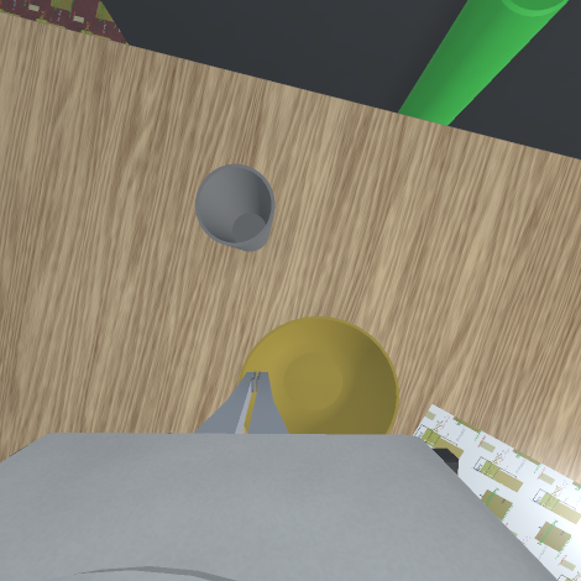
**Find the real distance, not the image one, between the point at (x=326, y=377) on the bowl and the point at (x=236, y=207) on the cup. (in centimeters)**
22.7 cm.

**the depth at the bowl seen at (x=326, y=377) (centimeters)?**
32.6 cm.

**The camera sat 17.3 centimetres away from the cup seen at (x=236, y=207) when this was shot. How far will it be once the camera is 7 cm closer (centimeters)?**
10.3 cm.

